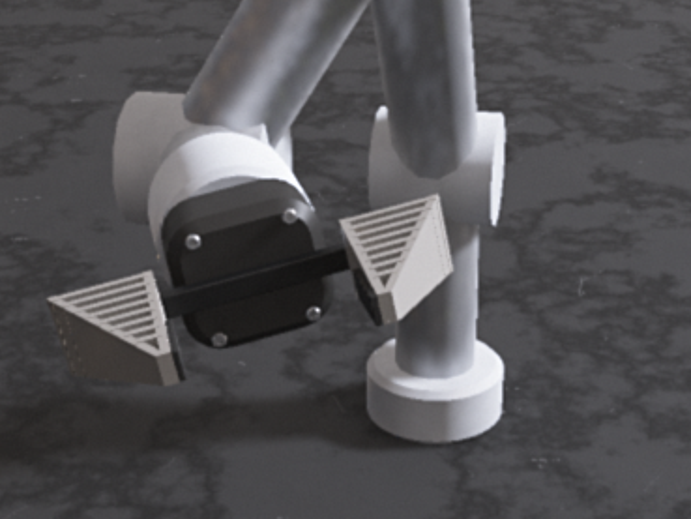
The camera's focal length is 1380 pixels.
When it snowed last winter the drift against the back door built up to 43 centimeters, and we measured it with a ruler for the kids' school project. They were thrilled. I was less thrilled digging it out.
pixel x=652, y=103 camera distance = 134.1 centimeters
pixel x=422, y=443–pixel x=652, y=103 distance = 66.7 centimeters
